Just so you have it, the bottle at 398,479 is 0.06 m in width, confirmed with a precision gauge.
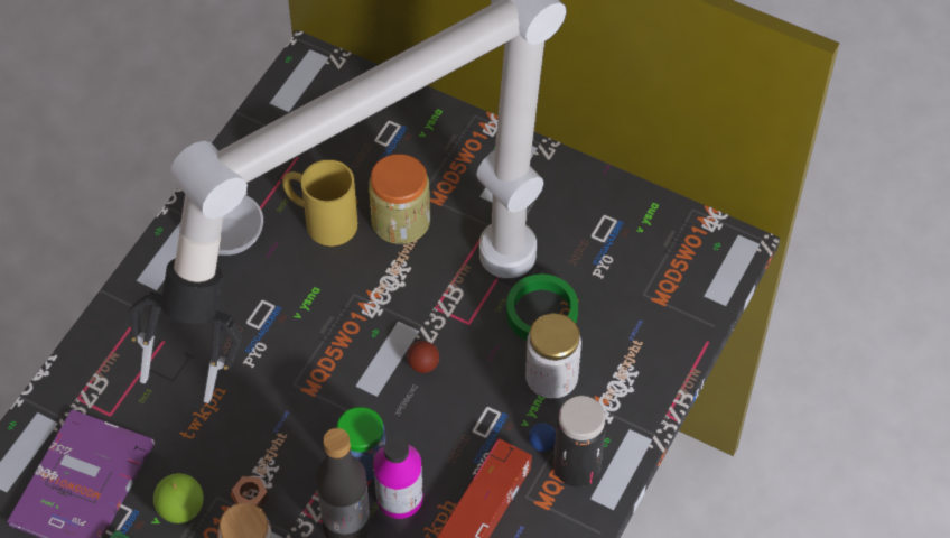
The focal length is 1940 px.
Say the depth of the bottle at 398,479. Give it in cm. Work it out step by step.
Physical span ≈ 6.0 cm (your figure)
Endpoints: (375, 479), (421, 475)
Apparent span = √((421 - 375)² + (479 - 475)²) = 46 px
Depth = focal length · physical span / apparent span = 1940 · 6.0 / 46 = 253.0 cm
